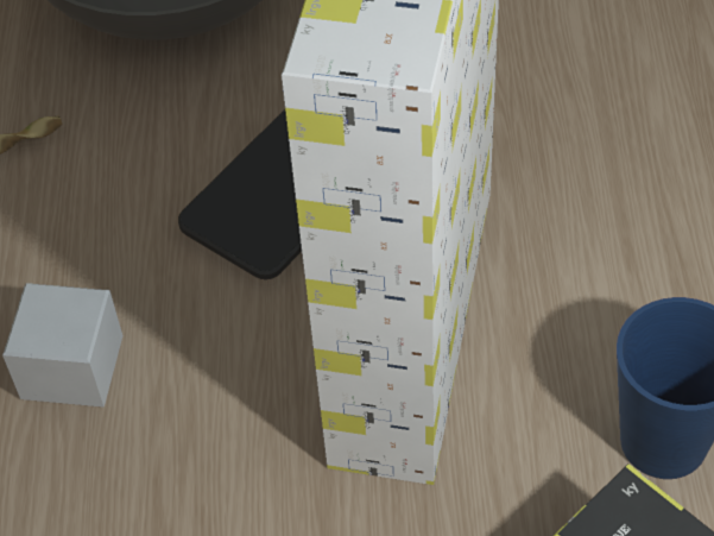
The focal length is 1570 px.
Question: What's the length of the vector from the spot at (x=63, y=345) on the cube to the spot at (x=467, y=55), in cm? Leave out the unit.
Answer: 29.1

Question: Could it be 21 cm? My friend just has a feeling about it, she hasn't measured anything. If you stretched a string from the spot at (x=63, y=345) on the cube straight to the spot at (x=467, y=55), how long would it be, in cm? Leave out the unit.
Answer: 29.1

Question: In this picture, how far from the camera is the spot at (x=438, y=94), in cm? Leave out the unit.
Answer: 62.7

